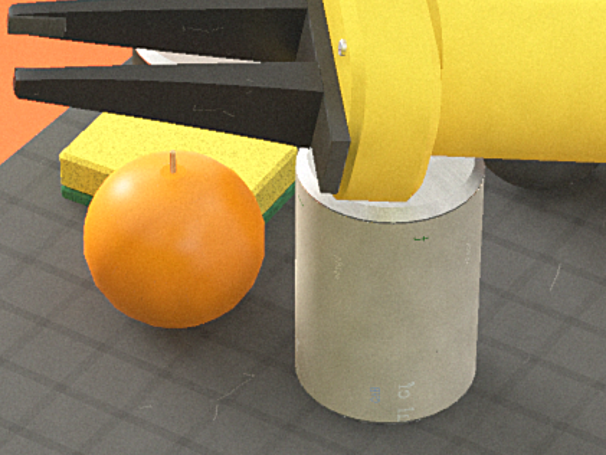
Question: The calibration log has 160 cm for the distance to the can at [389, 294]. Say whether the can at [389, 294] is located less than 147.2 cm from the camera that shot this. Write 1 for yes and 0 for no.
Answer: 0

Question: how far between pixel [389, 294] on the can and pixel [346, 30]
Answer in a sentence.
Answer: A string stretched from pixel [389, 294] on the can to pixel [346, 30] would measure 35.8 cm.

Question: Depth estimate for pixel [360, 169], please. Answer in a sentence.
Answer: Measured from the camera, pixel [360, 169] is 125.7 cm away.

